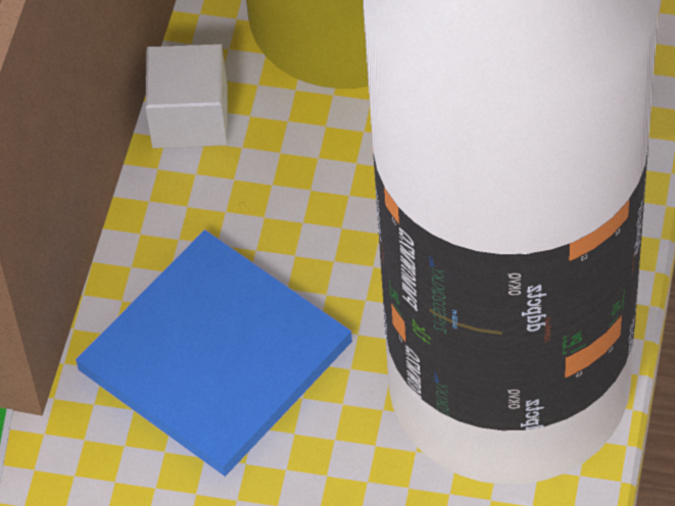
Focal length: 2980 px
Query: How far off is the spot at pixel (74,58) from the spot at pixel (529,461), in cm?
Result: Approx. 21.2 centimetres.
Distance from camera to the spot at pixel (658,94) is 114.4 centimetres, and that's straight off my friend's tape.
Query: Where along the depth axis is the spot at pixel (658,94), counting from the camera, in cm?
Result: 114.4 centimetres.
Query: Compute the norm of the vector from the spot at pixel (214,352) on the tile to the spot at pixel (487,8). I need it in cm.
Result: Approx. 27.5 centimetres.
